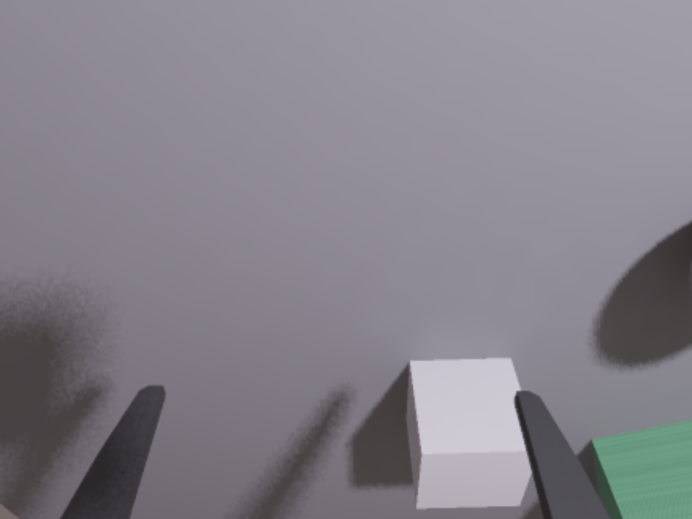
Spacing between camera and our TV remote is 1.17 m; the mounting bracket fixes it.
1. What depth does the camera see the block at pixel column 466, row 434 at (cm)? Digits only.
21
